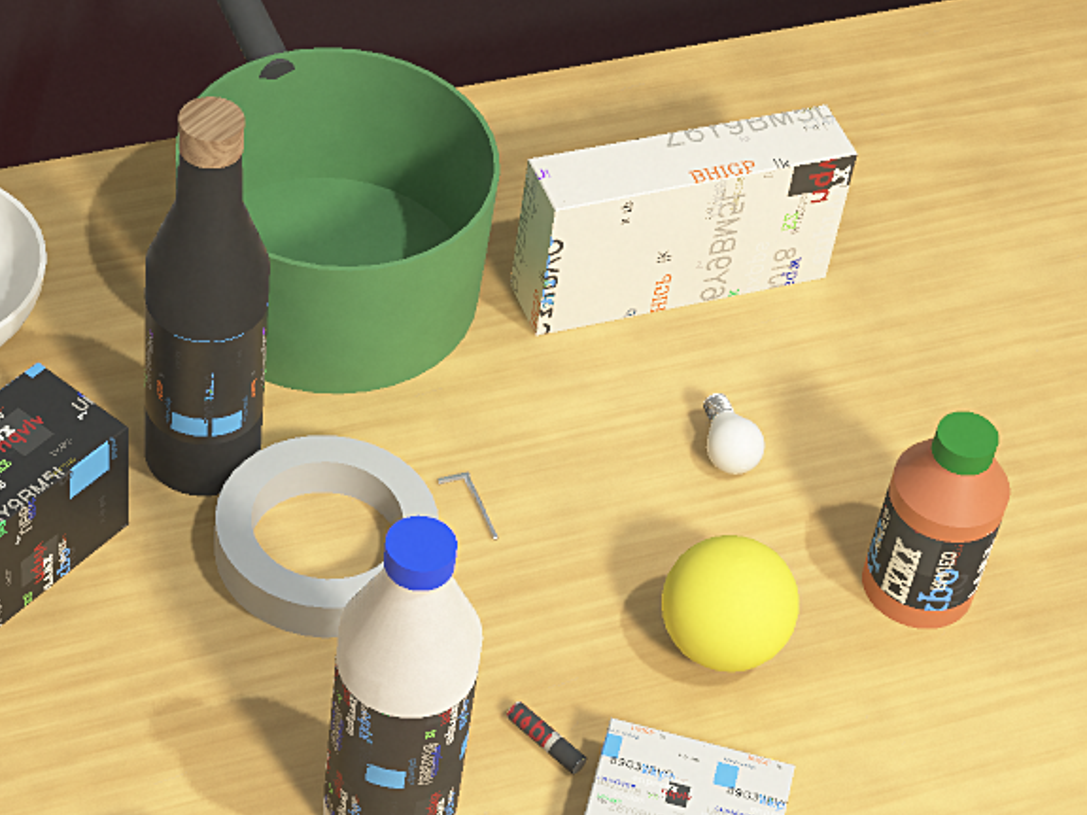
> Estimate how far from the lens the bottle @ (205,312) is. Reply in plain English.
Around 133 cm.
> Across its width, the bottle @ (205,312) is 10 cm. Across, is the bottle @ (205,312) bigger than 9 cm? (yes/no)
Yes.
